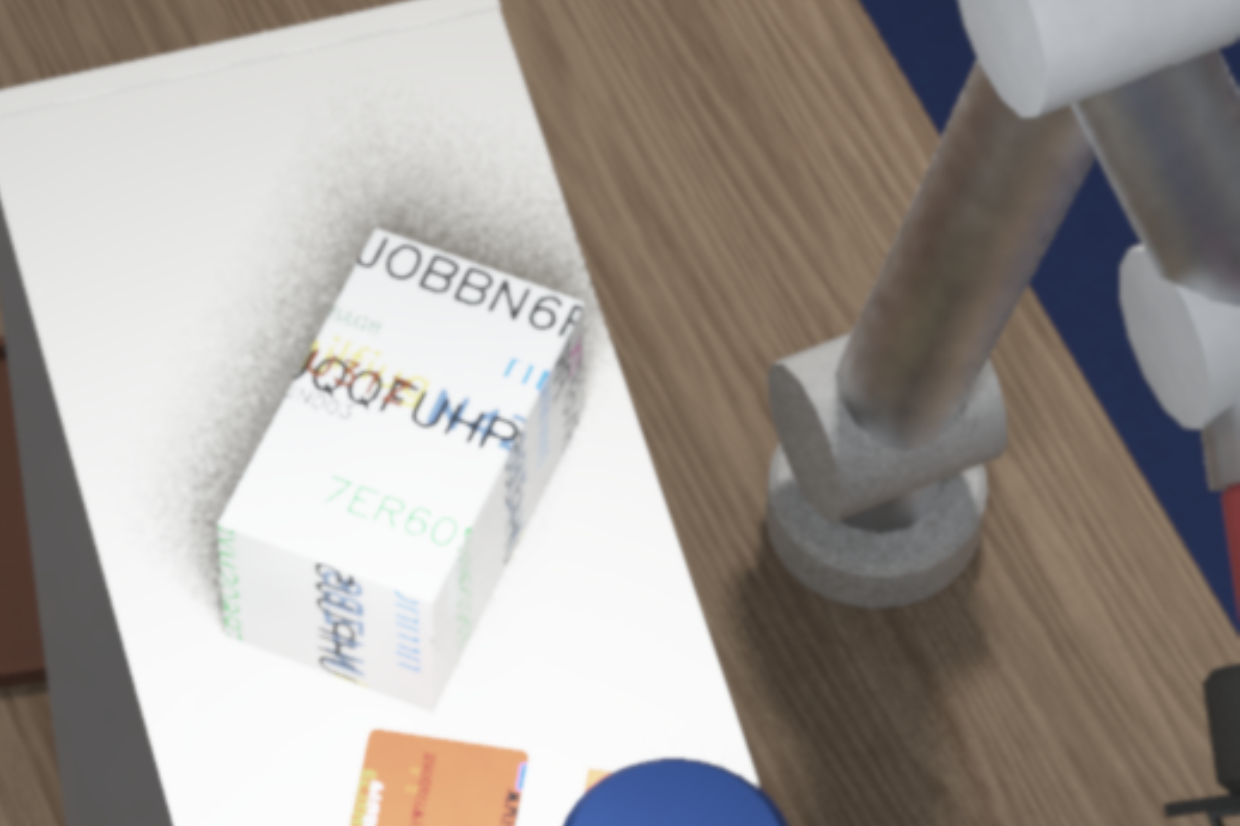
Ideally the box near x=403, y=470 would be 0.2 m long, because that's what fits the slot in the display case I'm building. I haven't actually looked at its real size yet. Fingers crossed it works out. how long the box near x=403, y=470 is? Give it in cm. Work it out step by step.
Depth ≈ 187.0 cm
Edge pixels: (303, 663), (498, 273)
Span in the image = √((498 − 303)² + (663 − 273)²) = 436 px
Focal length ≈ 5690 px
Actual span = depth × span in the image ÷ focal length = 187.0 × 436 ÷ 5690 = 14.3 cm
